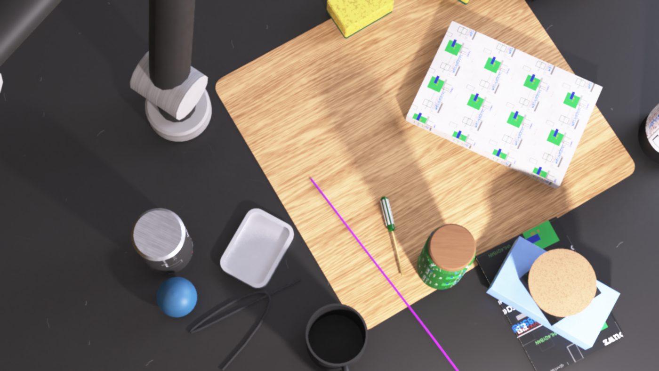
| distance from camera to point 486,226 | 163.3 centimetres |
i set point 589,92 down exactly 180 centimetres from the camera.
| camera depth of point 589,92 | 180 centimetres |
